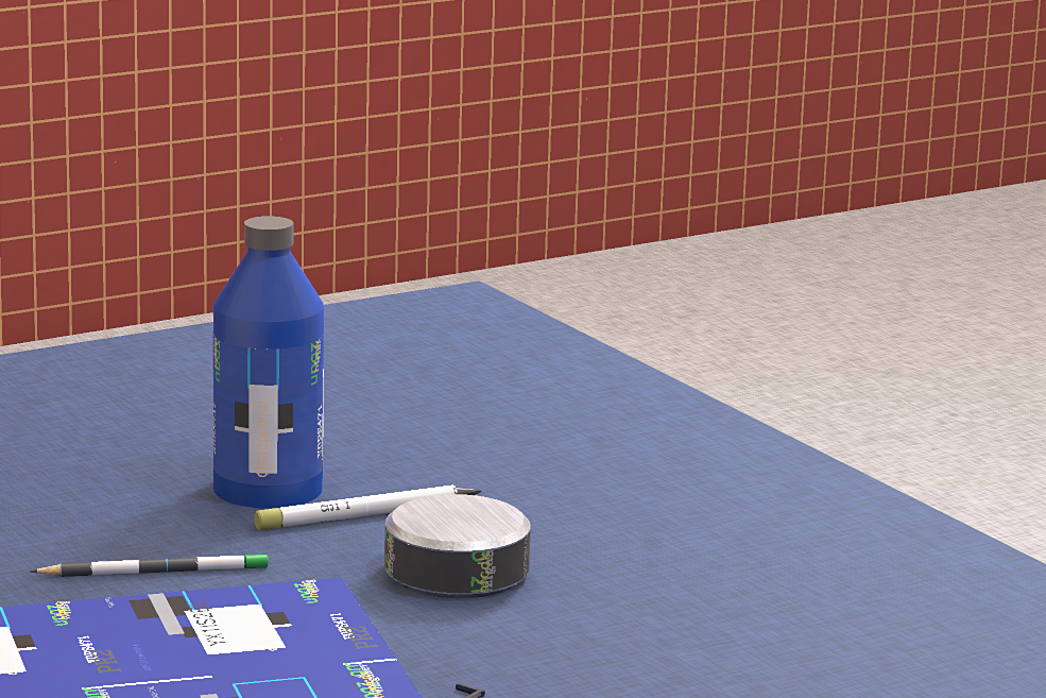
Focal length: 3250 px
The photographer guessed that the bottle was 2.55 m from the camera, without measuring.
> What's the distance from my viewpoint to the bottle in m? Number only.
1.97
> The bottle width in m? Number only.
0.07
